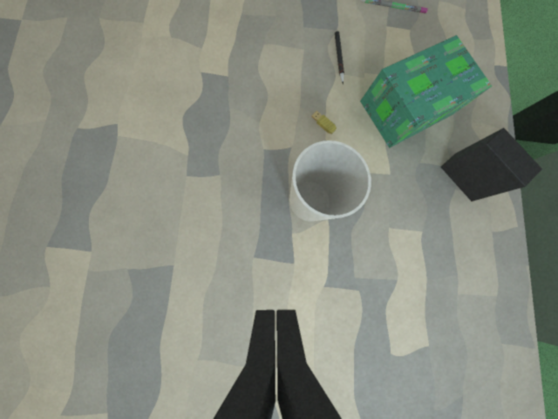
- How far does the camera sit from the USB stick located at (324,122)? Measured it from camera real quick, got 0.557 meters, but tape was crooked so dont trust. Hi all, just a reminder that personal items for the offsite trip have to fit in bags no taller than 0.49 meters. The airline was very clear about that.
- about 0.434 meters
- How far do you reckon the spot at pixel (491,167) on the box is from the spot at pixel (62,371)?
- about 0.61 meters
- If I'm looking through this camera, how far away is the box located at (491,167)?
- about 0.379 meters
